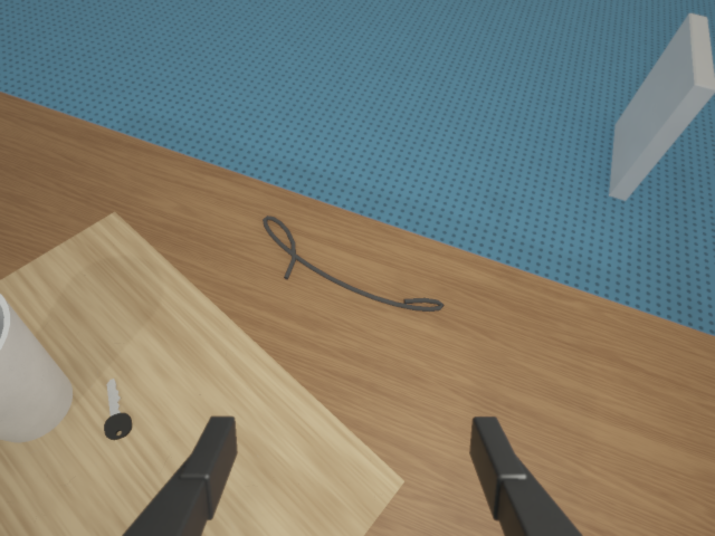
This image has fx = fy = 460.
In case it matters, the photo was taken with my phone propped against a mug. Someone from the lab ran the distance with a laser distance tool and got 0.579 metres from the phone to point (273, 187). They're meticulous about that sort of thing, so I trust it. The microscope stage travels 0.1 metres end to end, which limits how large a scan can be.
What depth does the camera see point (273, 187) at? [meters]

0.579 metres from the camera.

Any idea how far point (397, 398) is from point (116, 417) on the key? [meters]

0.253 metres

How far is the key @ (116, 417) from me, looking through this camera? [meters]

That's 0.406 metres.

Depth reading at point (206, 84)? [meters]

The depth is 1.955 metres.

